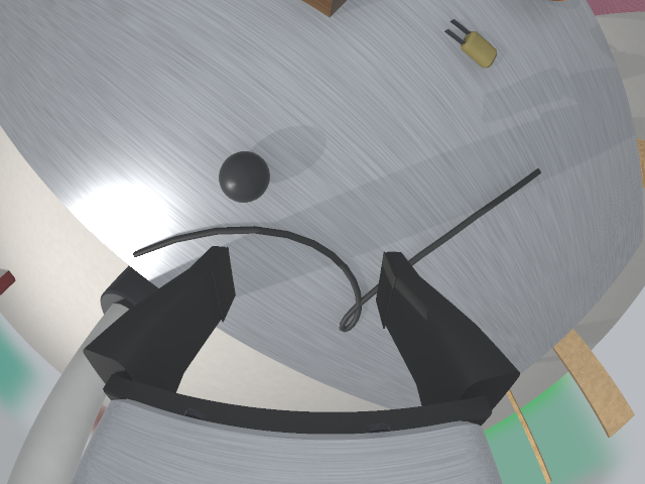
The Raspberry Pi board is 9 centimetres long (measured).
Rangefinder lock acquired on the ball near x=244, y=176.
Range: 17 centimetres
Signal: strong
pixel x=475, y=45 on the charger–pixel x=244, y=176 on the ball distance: 21 centimetres.
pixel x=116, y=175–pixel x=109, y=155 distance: 2 centimetres.
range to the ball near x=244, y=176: 17 centimetres.
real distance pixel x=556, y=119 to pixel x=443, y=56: 15 centimetres.
